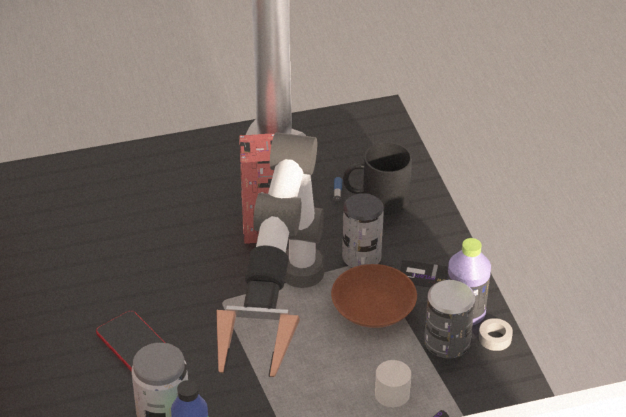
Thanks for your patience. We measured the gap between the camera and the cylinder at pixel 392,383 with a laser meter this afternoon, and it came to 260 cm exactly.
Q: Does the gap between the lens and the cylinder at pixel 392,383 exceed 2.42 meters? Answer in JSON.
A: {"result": true}
